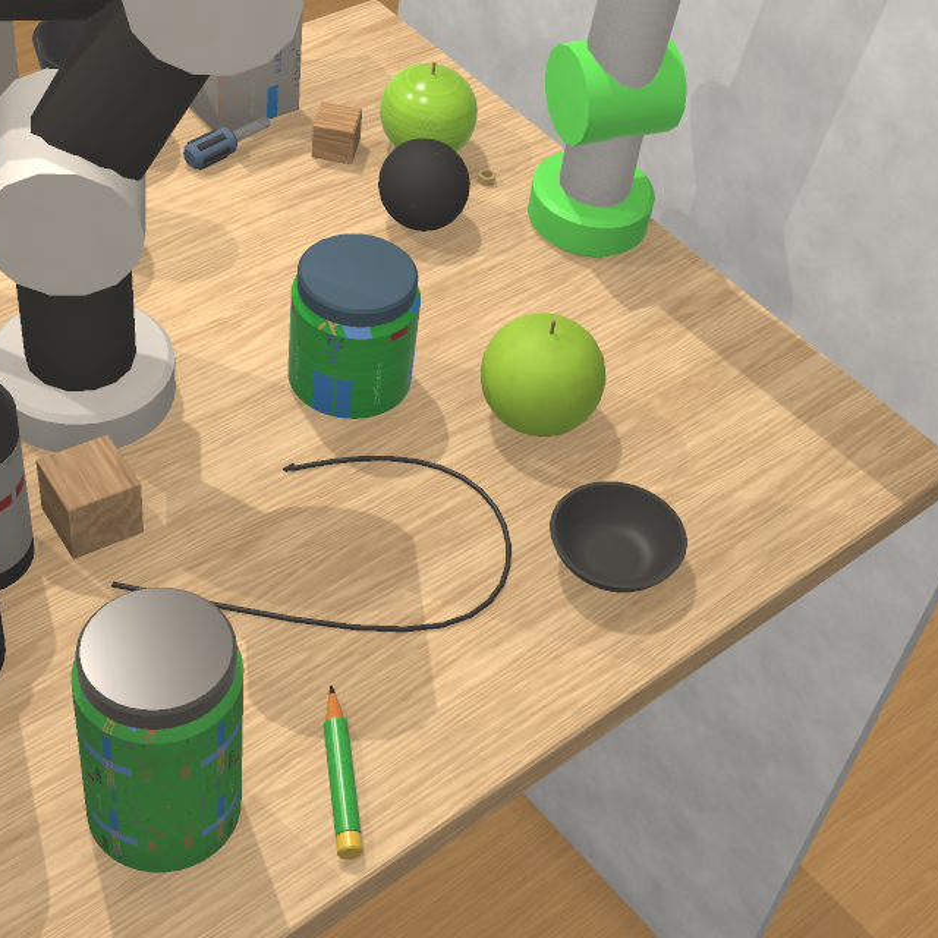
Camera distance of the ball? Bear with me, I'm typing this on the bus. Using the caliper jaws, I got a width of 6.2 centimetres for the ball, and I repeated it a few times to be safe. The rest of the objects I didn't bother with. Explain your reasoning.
Real span = 6.2 cm (as stated)
Opposite edges: (391, 152), (455, 216)
Span in pixels = √((455 - 391)² + (216 - 152)²) = 91 px
Focal length ≈ 1640 px
Depth = focal length · real span / span in pixels = 1640 · 6.2 / 91 = 111.7 cm
